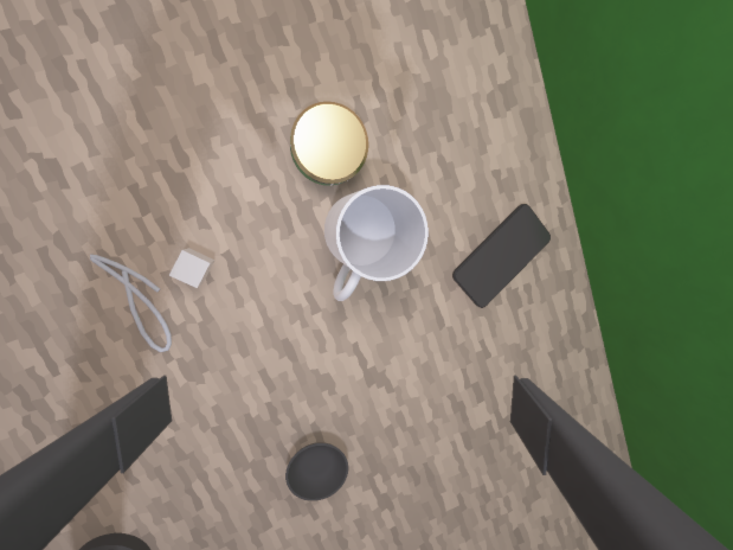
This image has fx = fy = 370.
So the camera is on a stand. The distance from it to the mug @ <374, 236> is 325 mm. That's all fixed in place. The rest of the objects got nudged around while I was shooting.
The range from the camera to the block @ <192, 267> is 279 mm.
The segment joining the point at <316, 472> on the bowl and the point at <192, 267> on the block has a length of 219 mm.
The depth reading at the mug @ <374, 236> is 325 mm.
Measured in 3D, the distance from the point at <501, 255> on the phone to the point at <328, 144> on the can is 190 mm.
